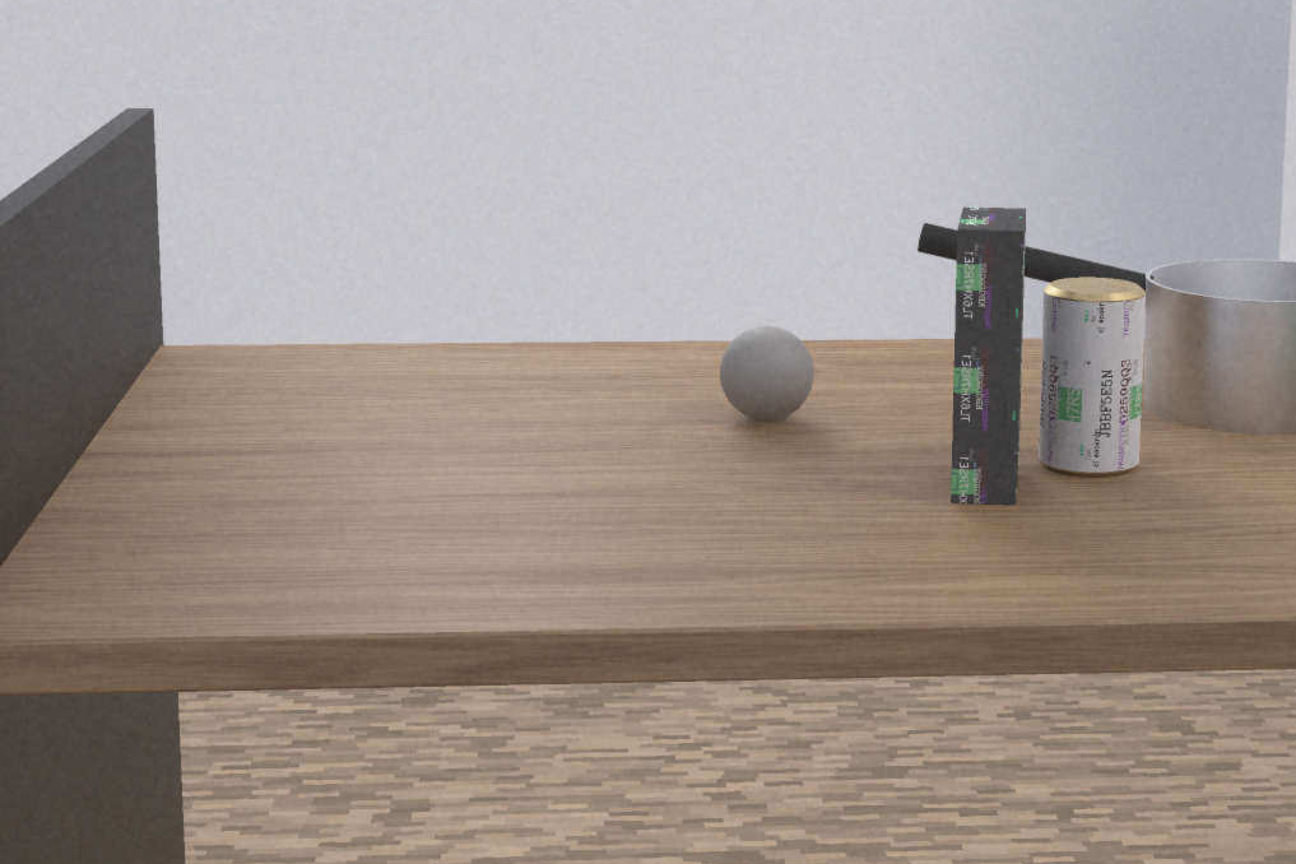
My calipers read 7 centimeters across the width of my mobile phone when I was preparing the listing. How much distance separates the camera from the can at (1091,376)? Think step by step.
Actual size ~ 6.4 cm
Opposite edges: (1042, 376), (1141, 379)
Size in pixels = sqrt((1141 - 1042)**2 + (379 - 376)**2) = 99 px
Focal length ~ 2610 px
Depth = focal length * actual size / size in pixels = 2610 * 6.4 / 99 = 168.7 cm
